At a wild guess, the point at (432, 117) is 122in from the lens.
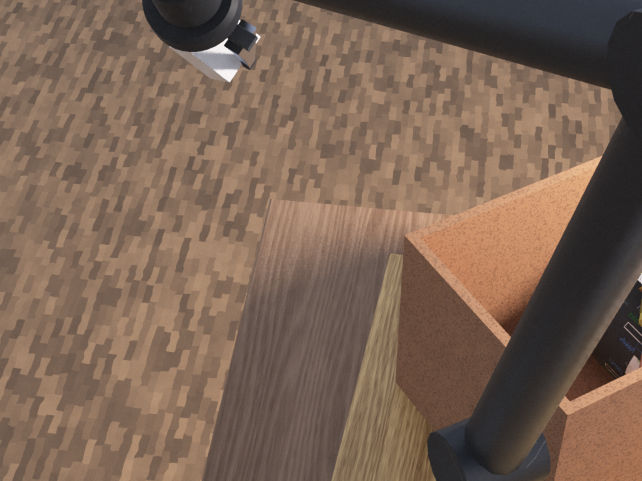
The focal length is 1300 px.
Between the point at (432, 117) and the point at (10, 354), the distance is 36in.
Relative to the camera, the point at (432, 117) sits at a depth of 96in.
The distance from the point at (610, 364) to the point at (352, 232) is 12in.
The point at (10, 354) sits 79in from the camera.
